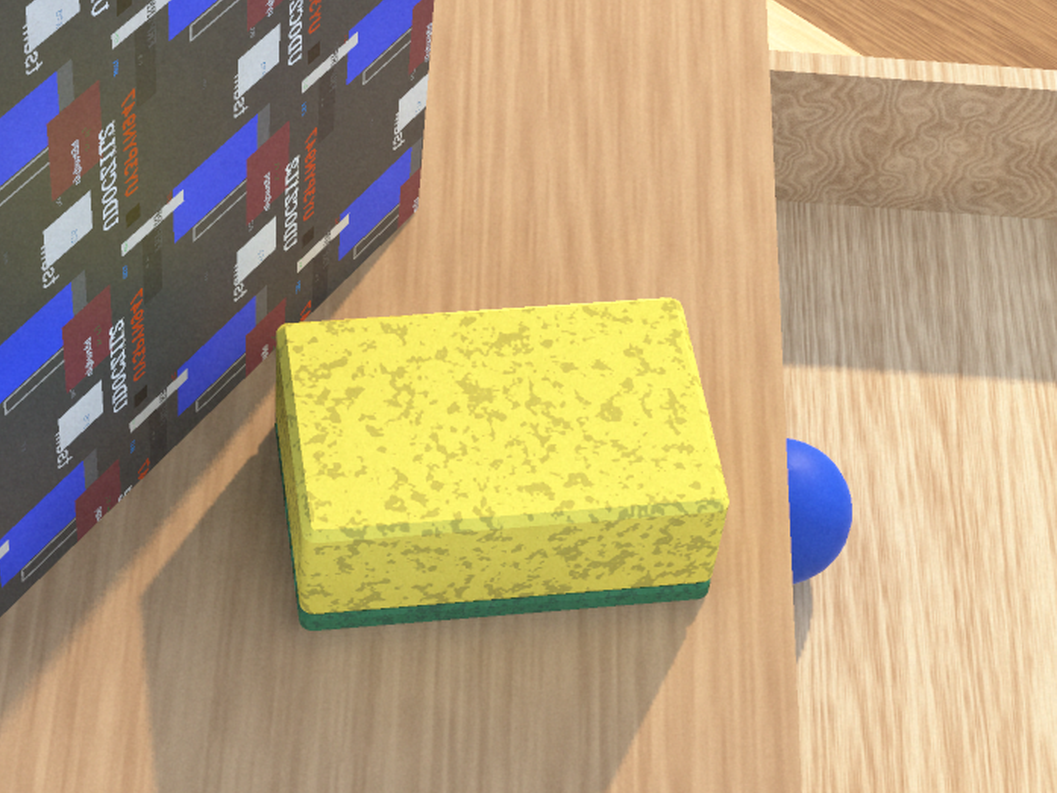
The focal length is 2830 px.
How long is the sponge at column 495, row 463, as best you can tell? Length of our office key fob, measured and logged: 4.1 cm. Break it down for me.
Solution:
Distance: about 63.5 cm
Endpoints: (280, 478), (714, 443)
Size in the image = sqrt((714 - 280)^2 + (478 - 443)^2) = 435 px
True size = distance * size in the image / focal length = 63.5 * 435 / 2830 = 9.8 cm
